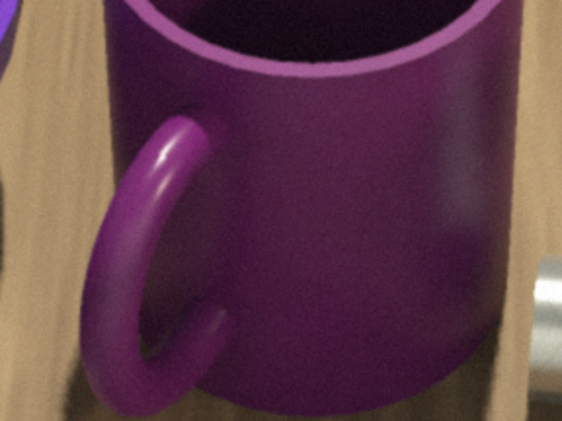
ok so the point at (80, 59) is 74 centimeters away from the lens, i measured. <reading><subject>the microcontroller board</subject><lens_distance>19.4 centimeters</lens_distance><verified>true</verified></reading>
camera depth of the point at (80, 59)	74 centimeters
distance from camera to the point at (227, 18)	69.7 centimeters
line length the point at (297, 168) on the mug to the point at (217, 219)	2.2 centimeters
